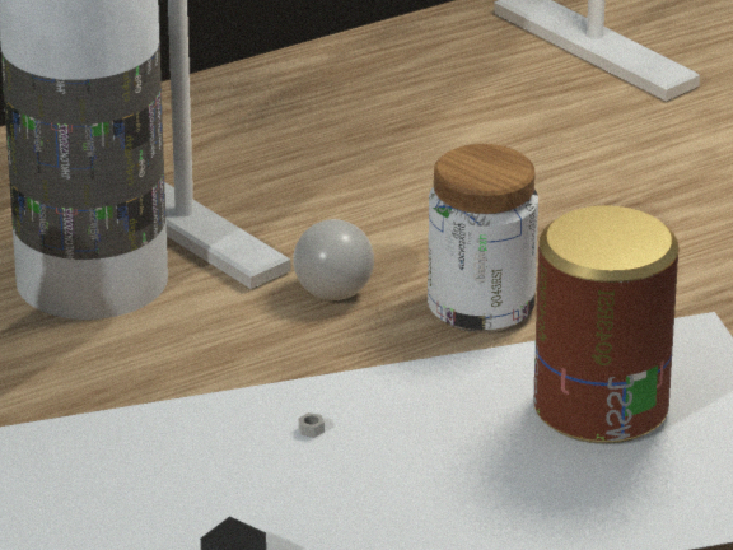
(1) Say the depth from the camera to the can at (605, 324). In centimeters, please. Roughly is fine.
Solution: 174 cm
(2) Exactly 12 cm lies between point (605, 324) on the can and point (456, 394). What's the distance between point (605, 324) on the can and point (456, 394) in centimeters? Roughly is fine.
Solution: 12 cm
